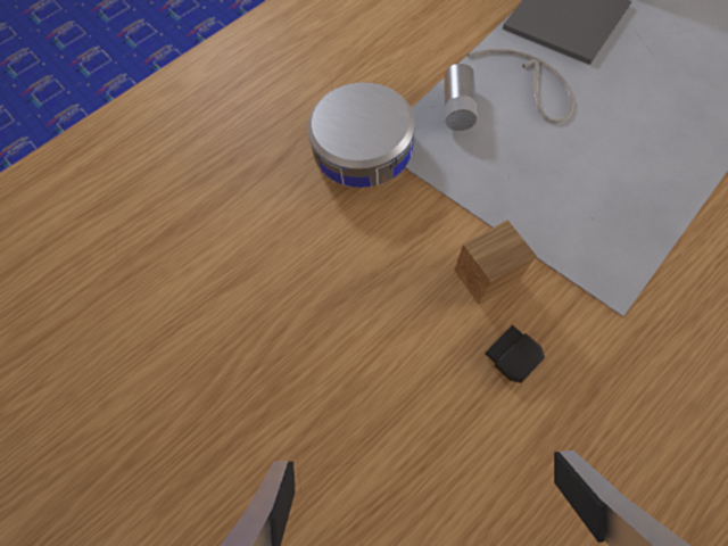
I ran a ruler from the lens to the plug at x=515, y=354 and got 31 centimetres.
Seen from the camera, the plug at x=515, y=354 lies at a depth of 31 centimetres.
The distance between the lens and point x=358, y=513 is 28.7 centimetres.
